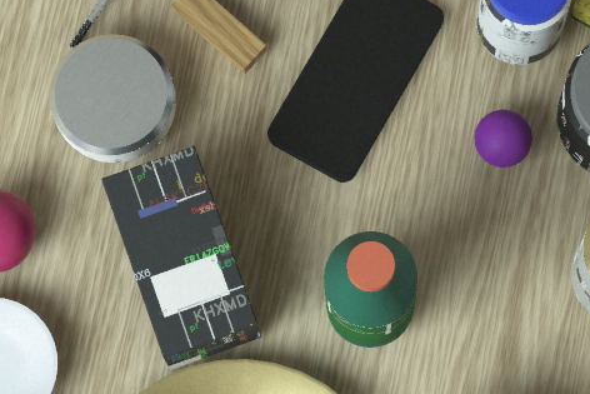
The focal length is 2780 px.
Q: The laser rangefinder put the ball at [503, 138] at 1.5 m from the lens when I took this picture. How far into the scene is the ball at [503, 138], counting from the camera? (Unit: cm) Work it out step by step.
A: Distance from the camera = 150.0 cm (your figure)
No estimate is needed, so the answer is 150.0 cm.
